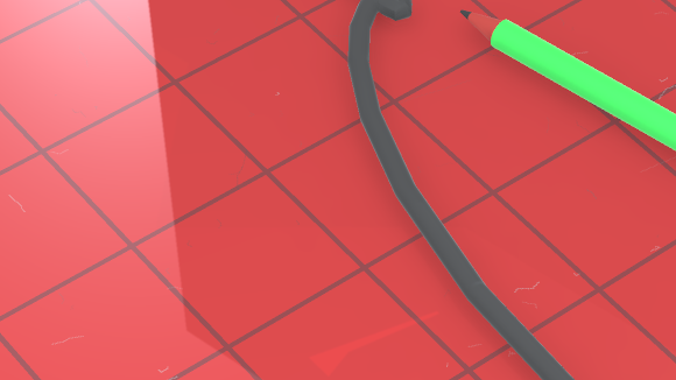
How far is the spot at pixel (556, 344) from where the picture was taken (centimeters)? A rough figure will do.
Roughly 71 centimetres from the viewpoint.
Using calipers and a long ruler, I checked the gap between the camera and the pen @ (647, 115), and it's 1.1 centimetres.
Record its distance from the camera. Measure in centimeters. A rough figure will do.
It looks closer to 75 centimetres, so I'd double-check that 1.1 centimetres.
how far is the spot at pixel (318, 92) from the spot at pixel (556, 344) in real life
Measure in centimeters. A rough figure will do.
Approximately 12 centimetres.
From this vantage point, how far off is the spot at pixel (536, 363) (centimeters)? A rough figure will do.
Maybe 70 centimetres.
